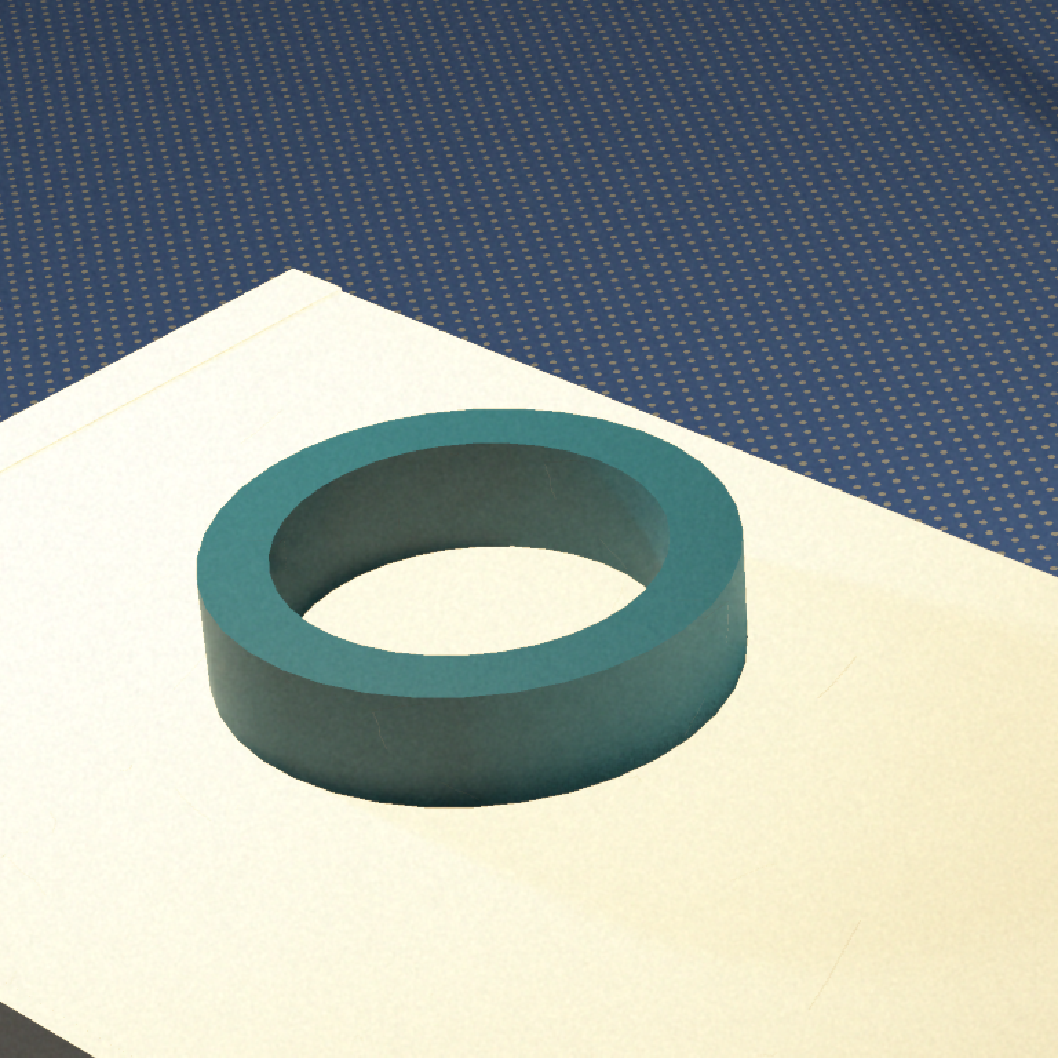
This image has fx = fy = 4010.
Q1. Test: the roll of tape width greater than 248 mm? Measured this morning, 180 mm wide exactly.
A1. No.

